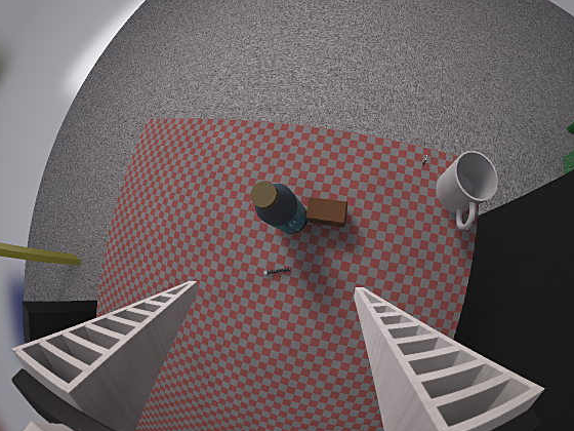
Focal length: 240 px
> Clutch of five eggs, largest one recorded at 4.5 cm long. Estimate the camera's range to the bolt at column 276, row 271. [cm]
38.5 cm
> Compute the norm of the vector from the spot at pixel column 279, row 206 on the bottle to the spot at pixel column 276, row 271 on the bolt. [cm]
14.3 cm
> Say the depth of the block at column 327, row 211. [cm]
34.7 cm
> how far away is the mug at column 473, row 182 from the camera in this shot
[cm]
32.4 cm
